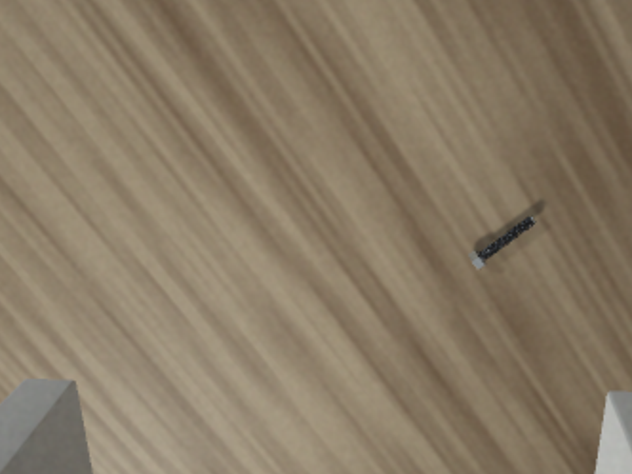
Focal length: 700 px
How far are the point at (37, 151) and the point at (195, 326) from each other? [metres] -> Estimated: 0.06 m.
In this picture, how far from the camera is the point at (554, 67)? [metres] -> About 0.16 m.
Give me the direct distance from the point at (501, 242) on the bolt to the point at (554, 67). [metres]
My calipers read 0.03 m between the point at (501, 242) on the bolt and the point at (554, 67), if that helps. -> 0.03 m, going by the figure you gave.
